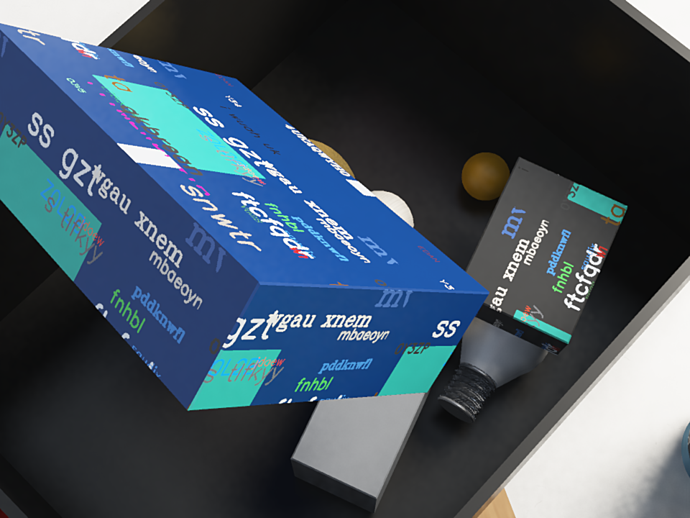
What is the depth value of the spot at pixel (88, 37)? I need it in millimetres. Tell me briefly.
Depth: 822mm.
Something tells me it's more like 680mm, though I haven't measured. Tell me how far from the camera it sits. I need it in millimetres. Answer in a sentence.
I'd say 822mm.
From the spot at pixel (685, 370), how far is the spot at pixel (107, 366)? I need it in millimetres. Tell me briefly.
About 355mm, straight-line.
